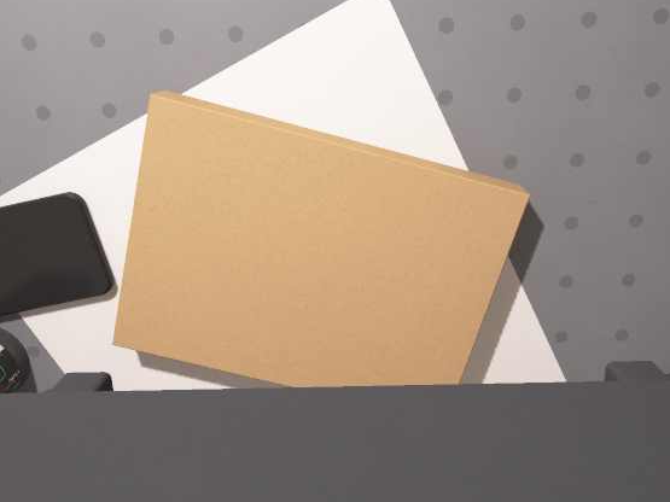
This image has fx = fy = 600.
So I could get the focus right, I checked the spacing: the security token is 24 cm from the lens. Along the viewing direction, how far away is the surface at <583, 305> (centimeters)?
42 cm
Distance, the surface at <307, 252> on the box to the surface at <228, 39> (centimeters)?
14 cm
